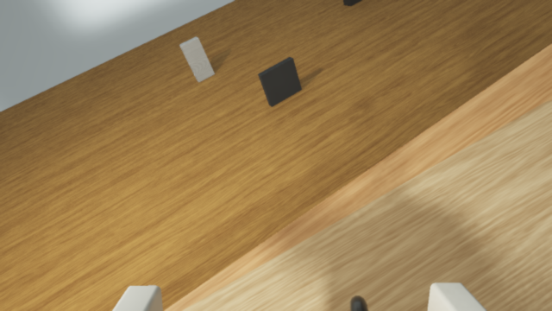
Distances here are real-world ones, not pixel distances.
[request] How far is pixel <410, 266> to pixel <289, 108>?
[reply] Roughly 171.4 centimetres.
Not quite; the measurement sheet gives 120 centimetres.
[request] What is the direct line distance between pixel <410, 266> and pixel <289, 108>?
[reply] 120 centimetres.
